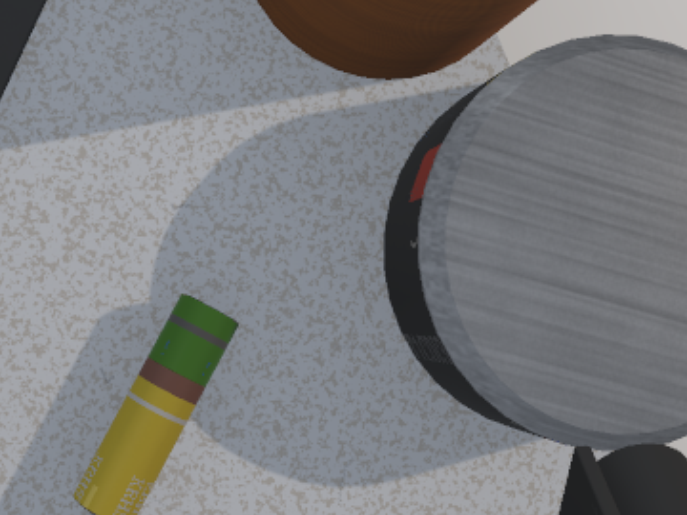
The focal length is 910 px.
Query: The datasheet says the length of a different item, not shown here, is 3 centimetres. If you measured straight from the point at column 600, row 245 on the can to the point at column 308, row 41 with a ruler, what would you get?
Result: Approximately 7.6 centimetres.
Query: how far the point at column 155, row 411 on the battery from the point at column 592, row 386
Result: Approximately 8.9 centimetres.
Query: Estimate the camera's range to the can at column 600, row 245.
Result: Approximately 18.6 centimetres.
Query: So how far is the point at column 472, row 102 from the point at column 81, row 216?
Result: Approximately 8.7 centimetres.
